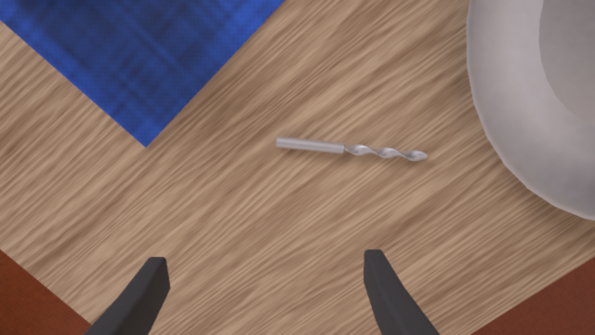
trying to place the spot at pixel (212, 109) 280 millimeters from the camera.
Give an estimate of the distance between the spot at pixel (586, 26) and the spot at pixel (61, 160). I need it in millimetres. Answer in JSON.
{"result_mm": 271}
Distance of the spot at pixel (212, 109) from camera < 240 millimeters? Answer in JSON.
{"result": true}
